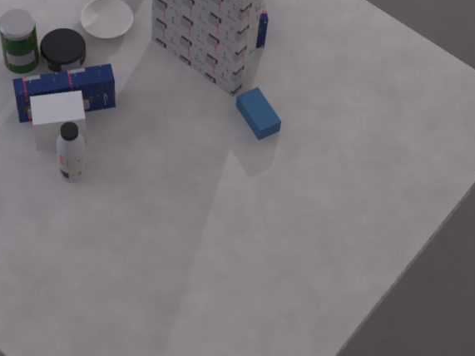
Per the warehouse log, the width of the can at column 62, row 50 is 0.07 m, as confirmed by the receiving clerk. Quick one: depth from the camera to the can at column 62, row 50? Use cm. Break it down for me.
Real size = 7.0 cm, as given
Opposite edges: (40, 50), (85, 50)
Size in the image = 85 − 40 = 45 px
Focal length ≈ 1190 px
Distance from the camera = focal length × real size ÷ size in the image = 1190 × 7.0 ÷ 45 = 185.1 cm
